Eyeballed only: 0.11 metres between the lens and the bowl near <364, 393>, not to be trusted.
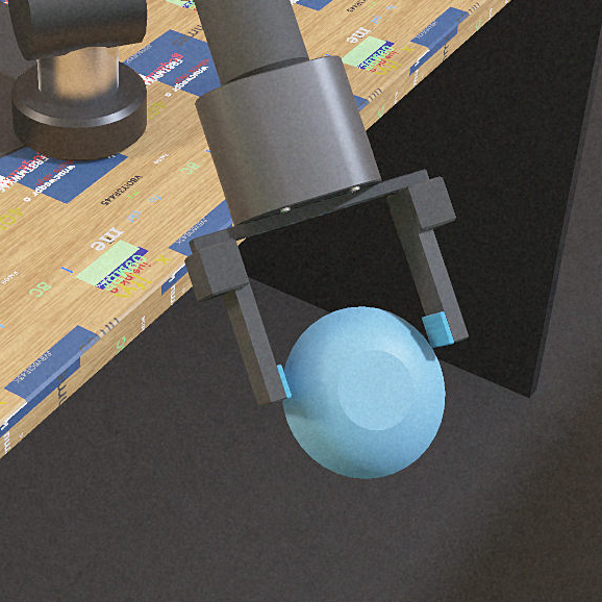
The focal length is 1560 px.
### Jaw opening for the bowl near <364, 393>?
Approximately 0.072 metres.

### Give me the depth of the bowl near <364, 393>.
Approximately 0.692 metres.

